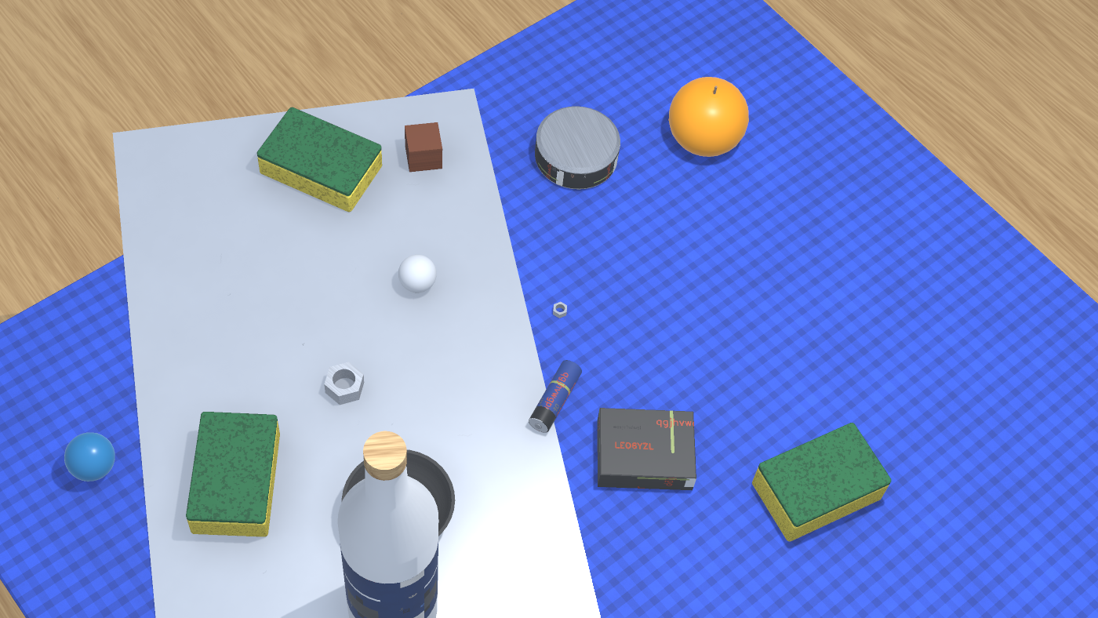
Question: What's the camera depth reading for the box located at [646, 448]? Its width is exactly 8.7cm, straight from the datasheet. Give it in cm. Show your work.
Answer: Actual size ≈ 8.7 cm (your figure)
Edges: (597, 447), (694, 450)
Apparent size = √((694 - 597)² + (450 - 447)²) = 97 px
Focal length ≈ 1580 px
Depth = focal length · actual size / apparent size = 1580 · 8.7 / 97 = 141.7 cm
